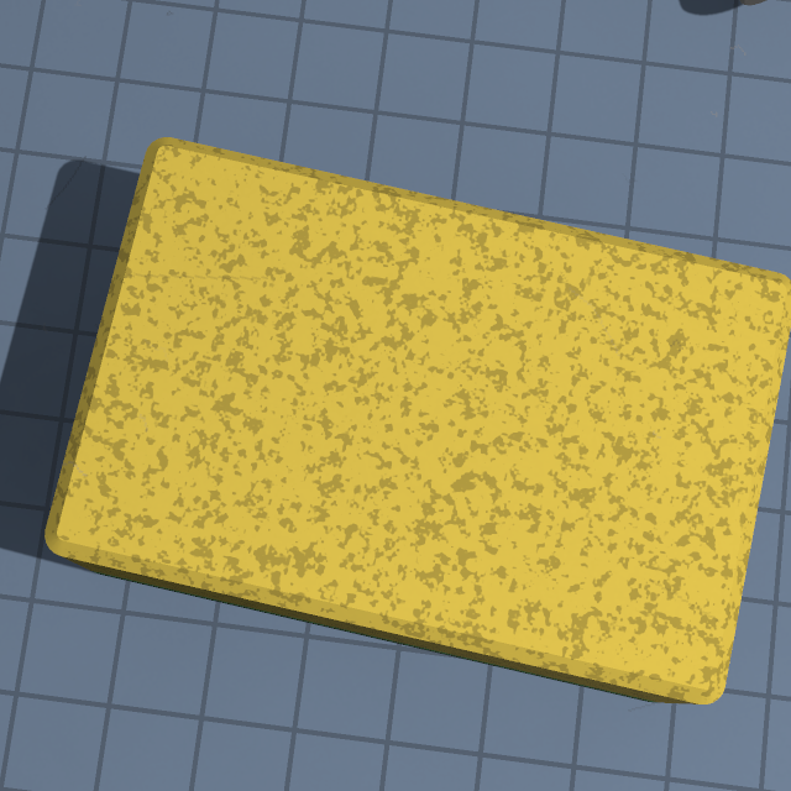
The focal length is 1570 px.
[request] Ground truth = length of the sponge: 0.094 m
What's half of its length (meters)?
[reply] 0.047
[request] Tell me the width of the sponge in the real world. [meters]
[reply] 0.062
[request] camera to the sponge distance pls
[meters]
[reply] 0.216
